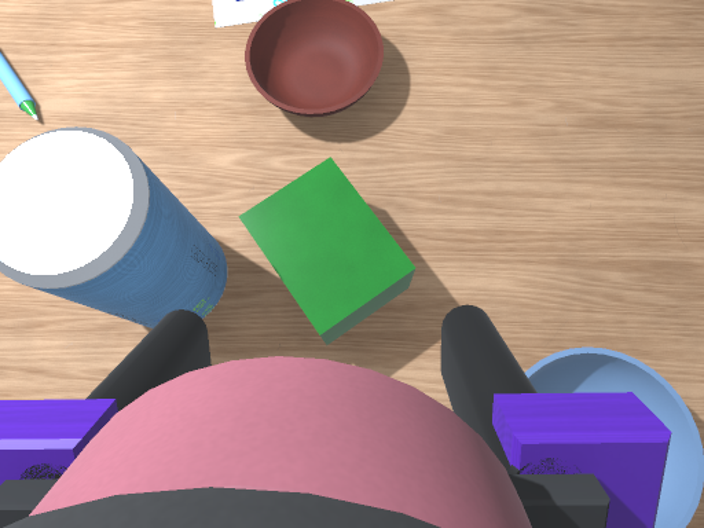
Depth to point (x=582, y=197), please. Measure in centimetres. approximately 31.4 cm
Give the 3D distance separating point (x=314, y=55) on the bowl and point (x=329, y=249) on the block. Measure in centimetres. approximately 15.6 cm
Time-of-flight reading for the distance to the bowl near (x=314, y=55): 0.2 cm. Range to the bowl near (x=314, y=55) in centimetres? 0.2 cm can't be right. It looks like about 34.1 cm.
